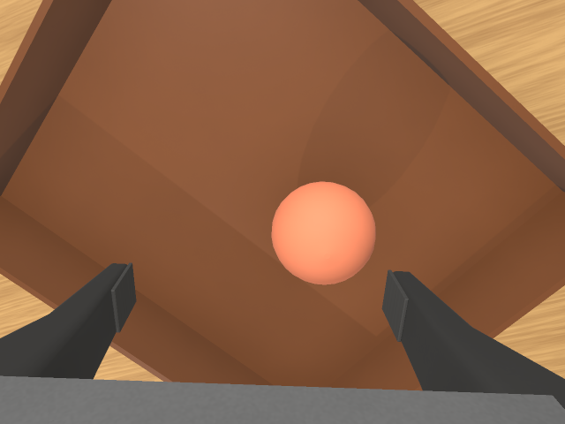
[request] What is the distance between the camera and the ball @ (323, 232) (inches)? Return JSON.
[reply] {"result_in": 7.6}
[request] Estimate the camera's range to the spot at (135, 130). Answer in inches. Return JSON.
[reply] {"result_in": 9}
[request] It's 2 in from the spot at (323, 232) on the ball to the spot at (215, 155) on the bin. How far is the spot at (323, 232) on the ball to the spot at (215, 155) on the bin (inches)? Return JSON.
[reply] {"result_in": 2}
